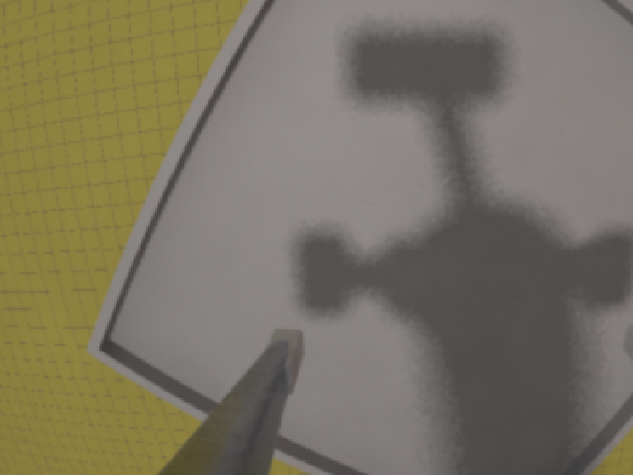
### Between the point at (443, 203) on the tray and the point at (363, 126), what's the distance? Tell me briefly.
Approximately 4.9 cm.

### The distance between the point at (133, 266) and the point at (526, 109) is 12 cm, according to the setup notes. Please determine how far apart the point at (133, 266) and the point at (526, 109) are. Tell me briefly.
The answer is 12 cm.

